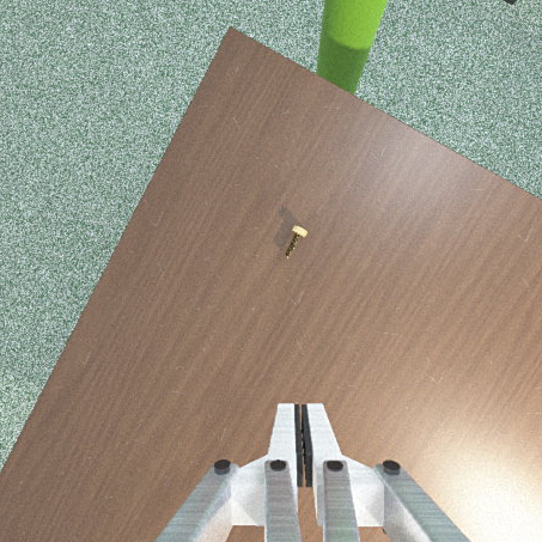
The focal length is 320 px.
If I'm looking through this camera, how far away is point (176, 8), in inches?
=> 49.5 inches
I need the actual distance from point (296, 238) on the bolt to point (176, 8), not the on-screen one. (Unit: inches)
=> 51.4 inches
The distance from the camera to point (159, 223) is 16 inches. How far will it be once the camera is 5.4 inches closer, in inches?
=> 10.6 inches
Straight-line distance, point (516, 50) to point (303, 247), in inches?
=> 48.6 inches
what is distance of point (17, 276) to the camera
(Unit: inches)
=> 47.2 inches
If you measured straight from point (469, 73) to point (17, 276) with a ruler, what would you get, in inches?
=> 67.6 inches
